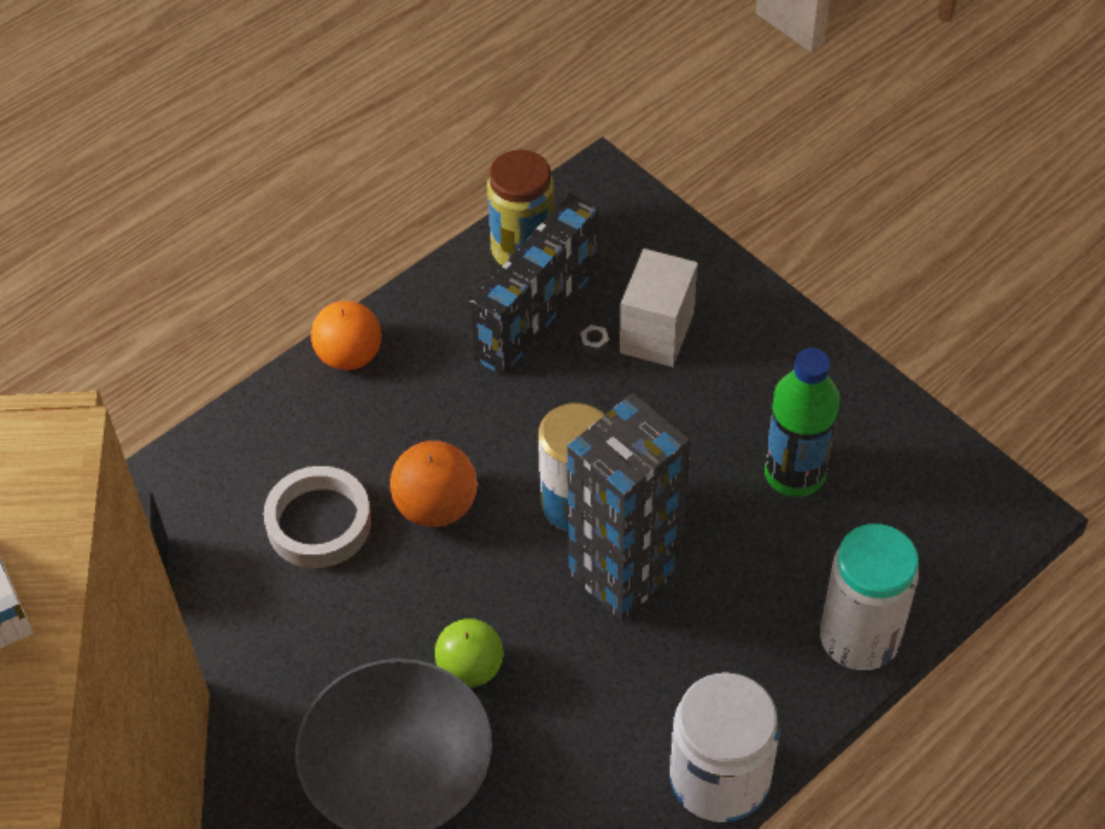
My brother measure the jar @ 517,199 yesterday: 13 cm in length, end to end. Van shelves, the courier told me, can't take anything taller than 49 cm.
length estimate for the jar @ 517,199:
13 cm
